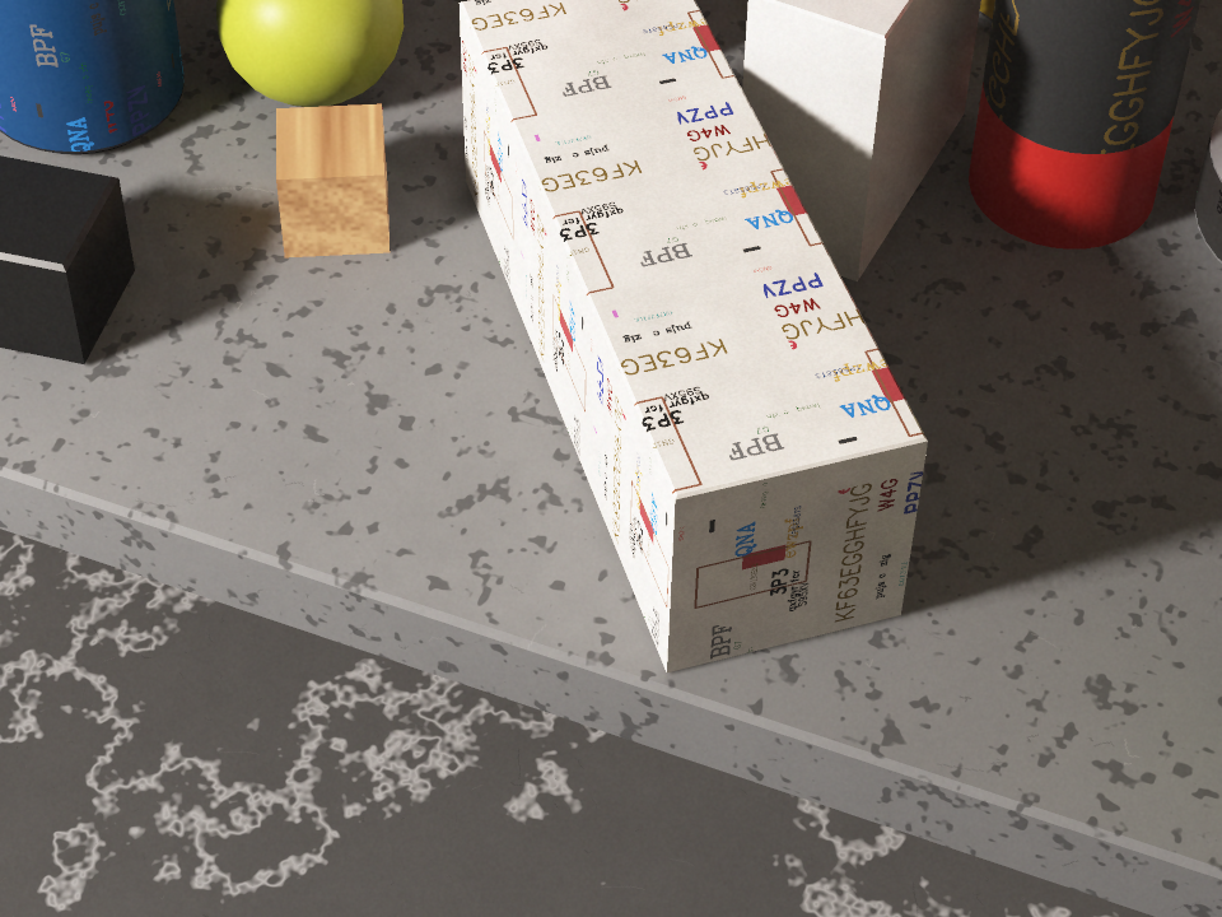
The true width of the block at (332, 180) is 0.03 meters.
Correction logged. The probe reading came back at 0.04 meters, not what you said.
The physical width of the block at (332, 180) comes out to 0.04 meters.
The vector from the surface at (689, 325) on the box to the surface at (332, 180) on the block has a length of 0.18 meters.
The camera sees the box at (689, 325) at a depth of 0.84 meters.
